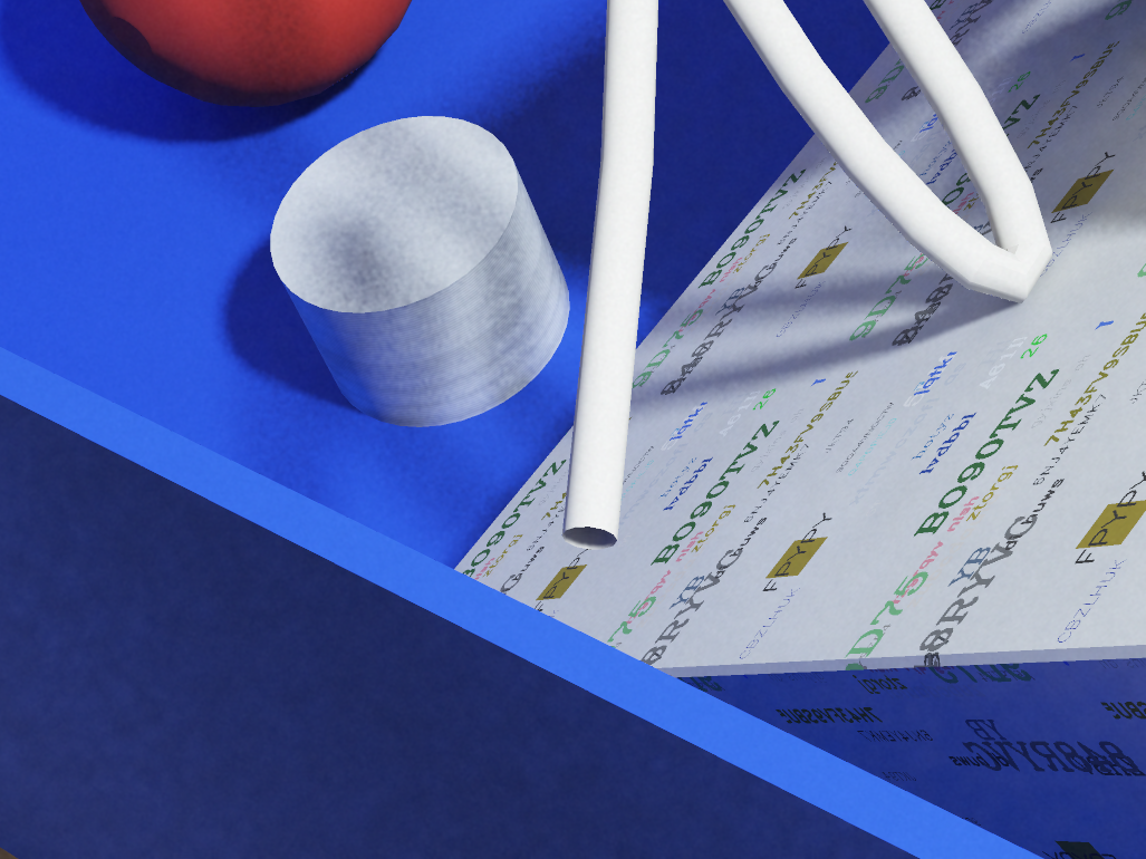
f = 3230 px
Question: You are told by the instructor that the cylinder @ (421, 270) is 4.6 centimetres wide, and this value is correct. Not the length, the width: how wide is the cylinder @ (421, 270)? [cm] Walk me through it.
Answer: Physical size ≈ 4.6 cm, as given
No estimate is needed, so the answer is 4.6 cm.
